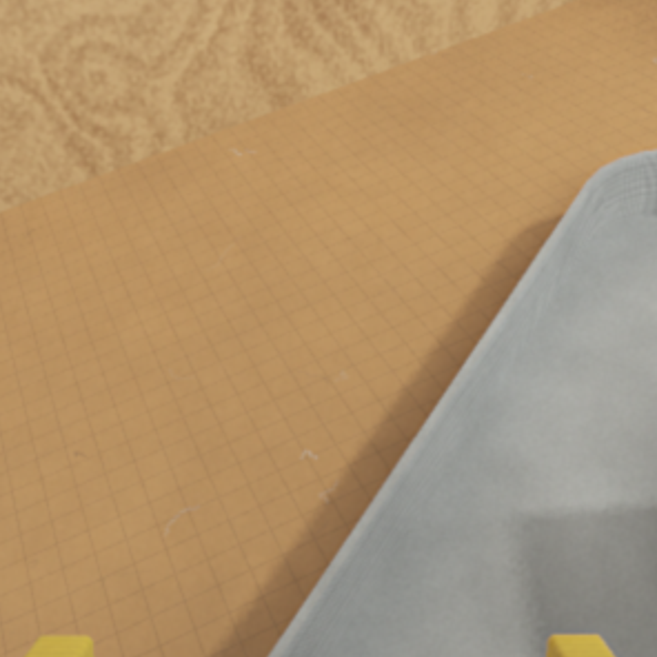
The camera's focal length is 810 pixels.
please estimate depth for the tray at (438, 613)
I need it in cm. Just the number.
16.7
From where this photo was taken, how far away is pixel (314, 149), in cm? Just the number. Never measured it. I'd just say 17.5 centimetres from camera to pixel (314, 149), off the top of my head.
33.5
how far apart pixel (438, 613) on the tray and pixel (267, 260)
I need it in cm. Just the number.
14.9
